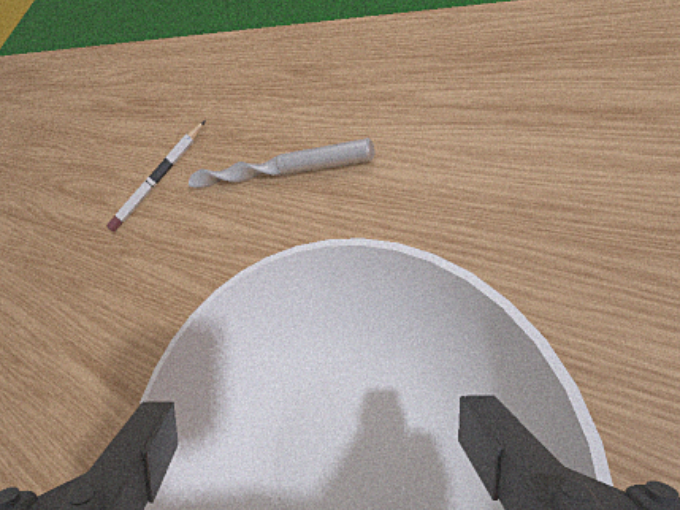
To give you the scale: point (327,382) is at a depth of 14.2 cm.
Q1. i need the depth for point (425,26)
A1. 20.1 cm

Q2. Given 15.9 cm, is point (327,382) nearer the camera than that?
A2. Yes

